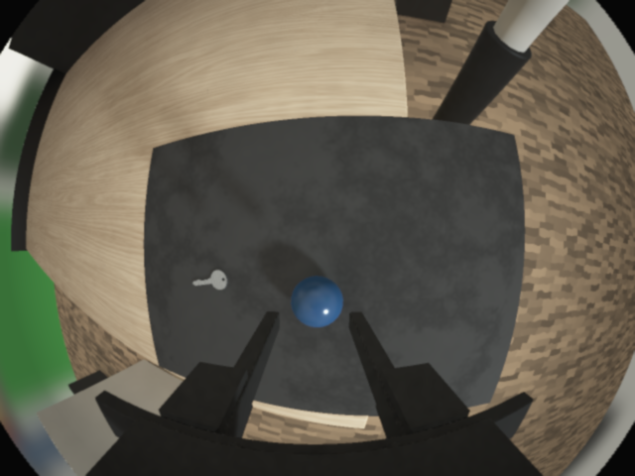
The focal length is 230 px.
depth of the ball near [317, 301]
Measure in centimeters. 18.1 centimeters
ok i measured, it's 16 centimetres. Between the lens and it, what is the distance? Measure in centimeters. 16 centimeters
